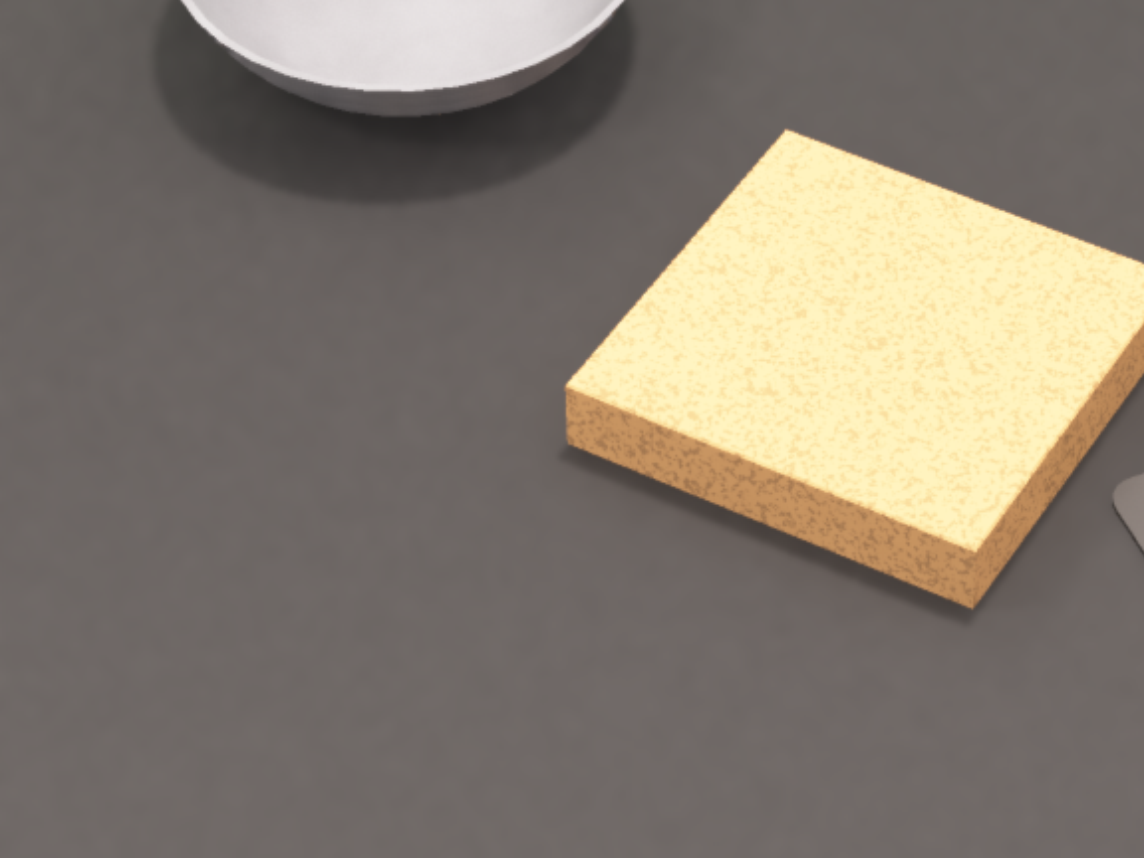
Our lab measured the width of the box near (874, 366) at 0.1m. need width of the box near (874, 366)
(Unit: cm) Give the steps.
True size ~ 10.0 cm (given)
Answer: 10.0 cm
